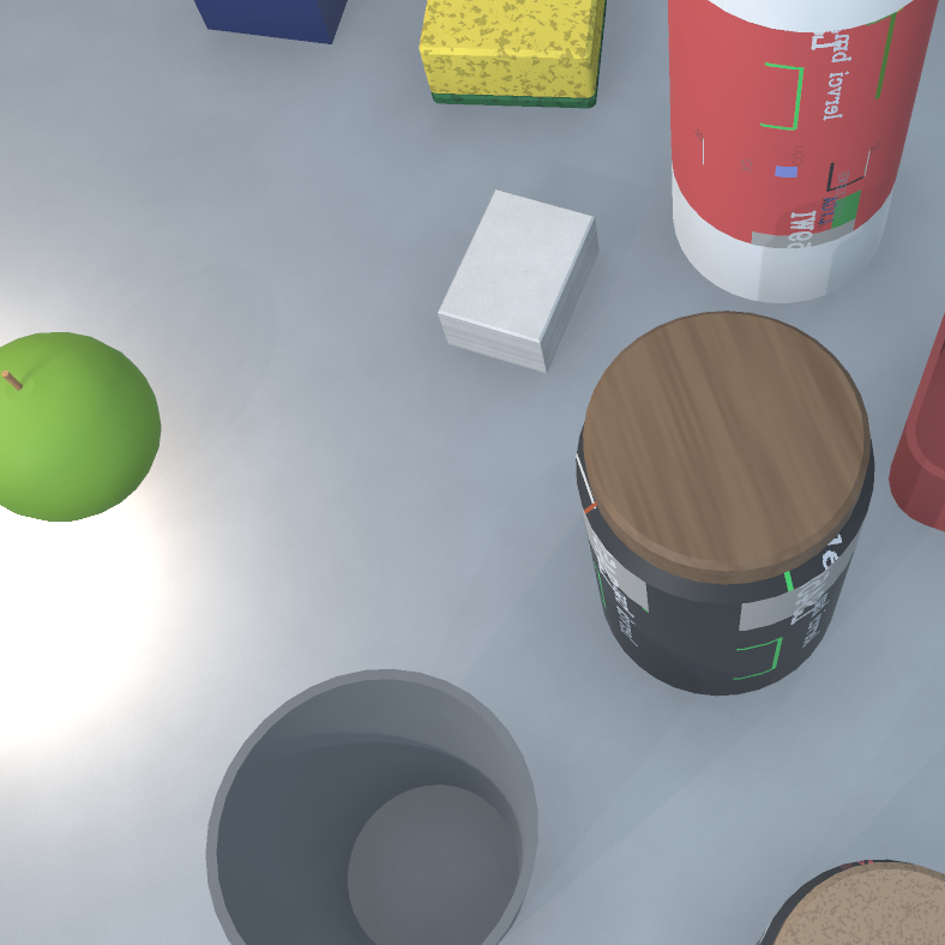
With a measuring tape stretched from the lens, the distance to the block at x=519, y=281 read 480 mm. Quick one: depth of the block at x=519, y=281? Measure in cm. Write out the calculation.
Distance ≈ 48.0 cm, as given
Answer: 48.0 cm
